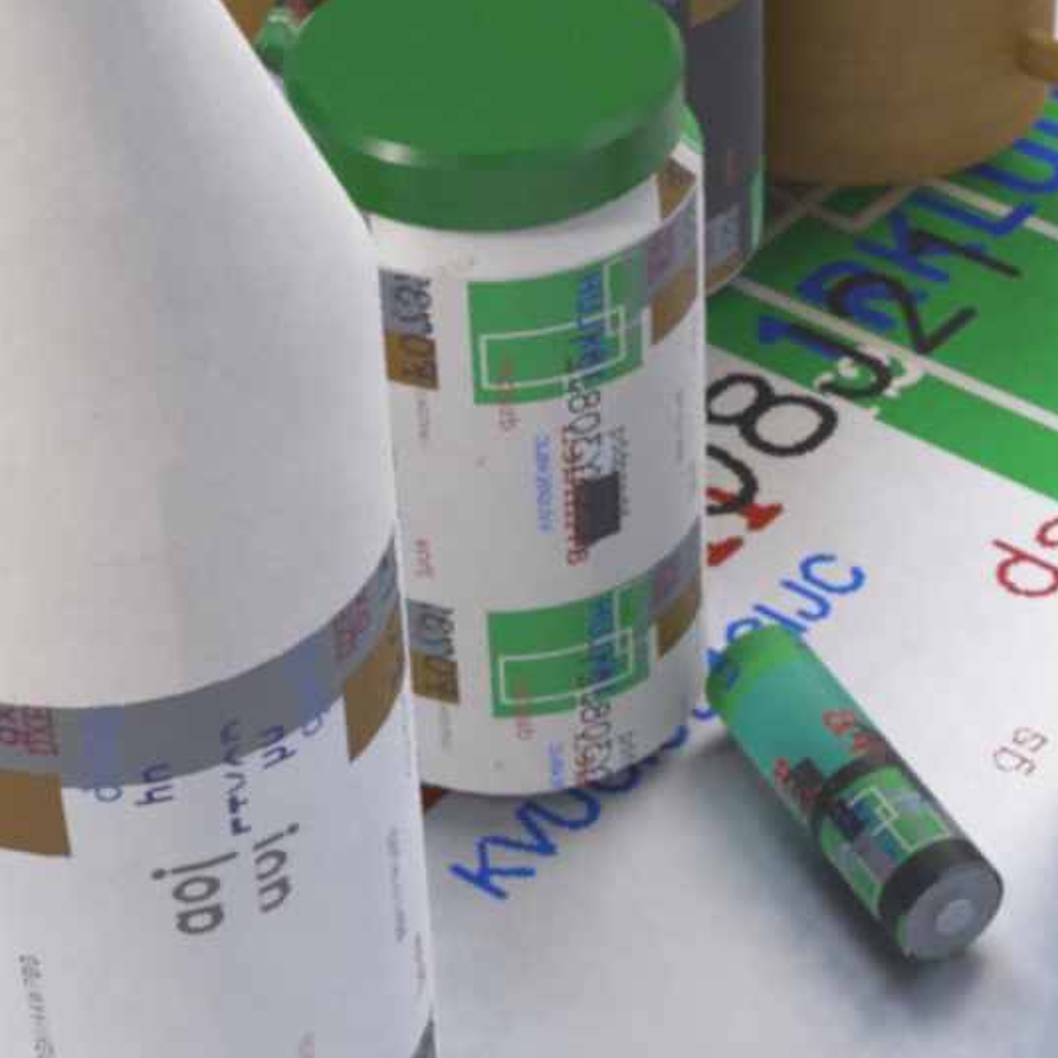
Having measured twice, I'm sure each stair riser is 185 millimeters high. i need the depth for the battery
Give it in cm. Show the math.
Actual size ≈ 2.0 cm
Edges: (806, 829), (897, 753)
Size in the image = √((897 - 806)² + (829 - 753)²) = 119 px
Focal length ≈ 3650 px
Distance = focal length · actual size / size in the image = 3650 · 2.0 / 119 = 61.3 cm
